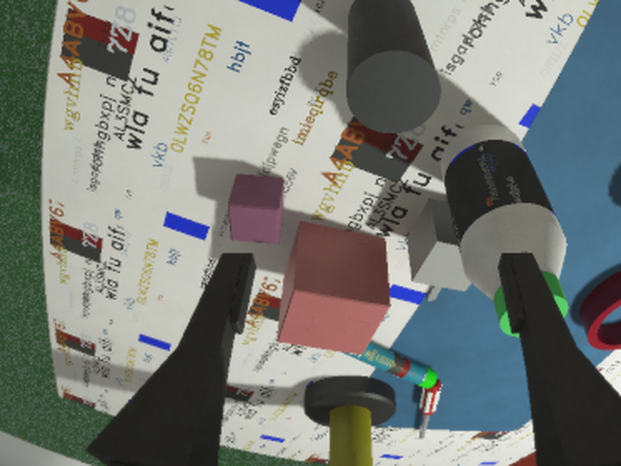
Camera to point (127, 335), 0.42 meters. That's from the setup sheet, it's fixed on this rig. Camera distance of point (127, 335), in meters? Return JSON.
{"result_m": 0.42}
